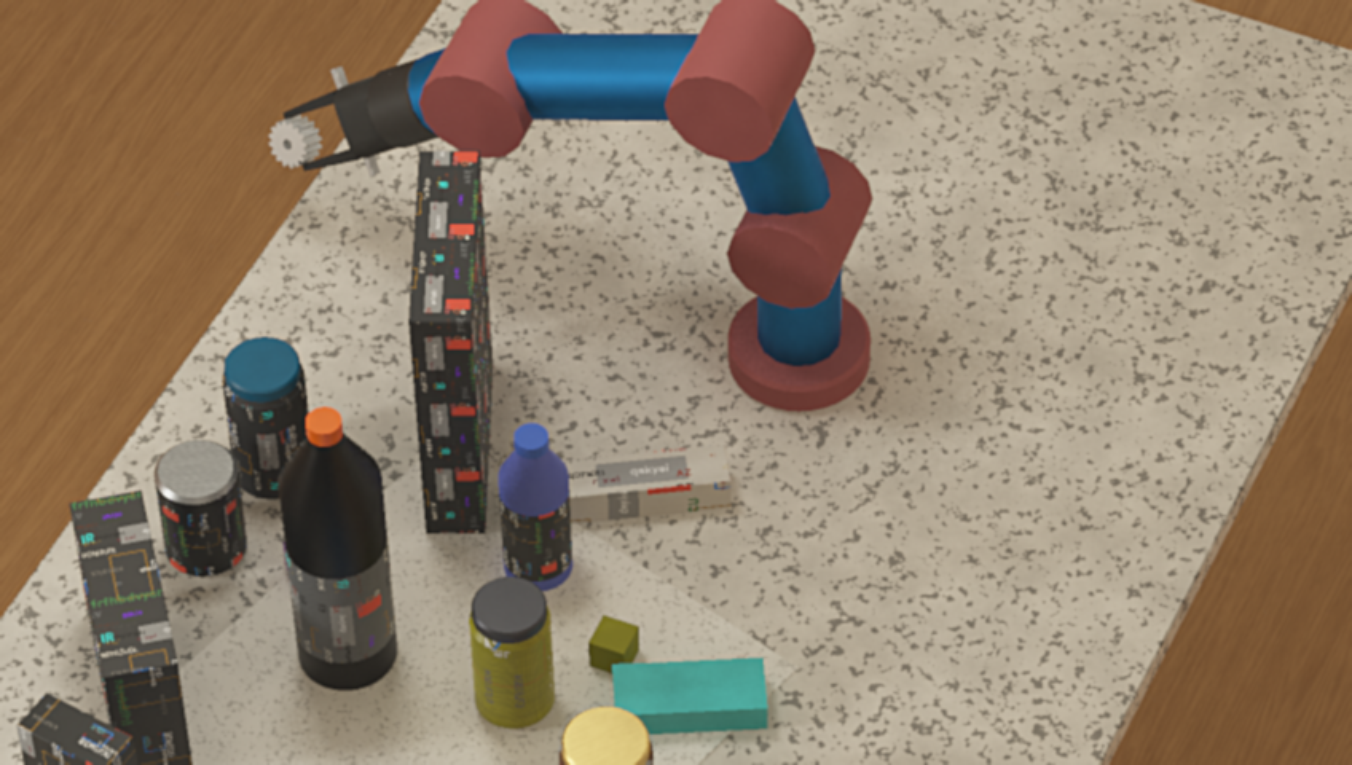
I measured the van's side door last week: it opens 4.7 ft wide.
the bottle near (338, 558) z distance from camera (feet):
13.6
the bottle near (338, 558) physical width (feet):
0.3
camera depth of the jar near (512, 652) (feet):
13.6
